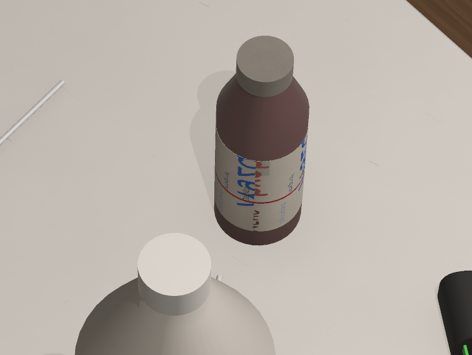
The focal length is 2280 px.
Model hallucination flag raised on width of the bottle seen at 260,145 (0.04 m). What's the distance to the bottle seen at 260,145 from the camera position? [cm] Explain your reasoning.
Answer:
Real size ~ 4.9 cm
Edge pixels: (215, 138), (306, 142)
Apparent size = sqrt((306 - 215)**2 + (142 - 138)**2) = 91 px
Depth = focal length * real size / apparent size = 2280 * 4.9 / 91 = 122.8 cm
